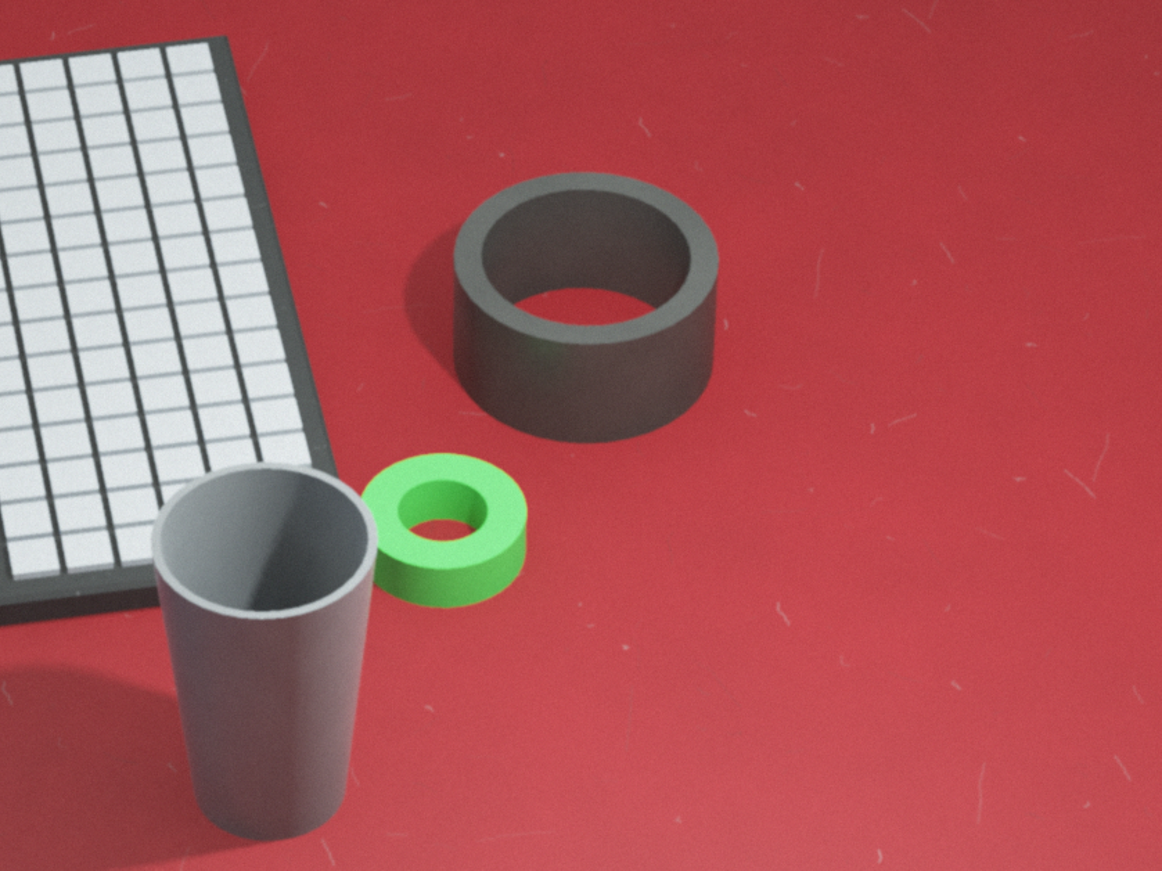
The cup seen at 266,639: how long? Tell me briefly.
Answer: Around 0.13m long.
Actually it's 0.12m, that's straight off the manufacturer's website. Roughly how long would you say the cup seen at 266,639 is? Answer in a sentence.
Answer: I'll go with the given 0.12m.
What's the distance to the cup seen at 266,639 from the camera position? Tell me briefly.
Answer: Depth: 1.65m.
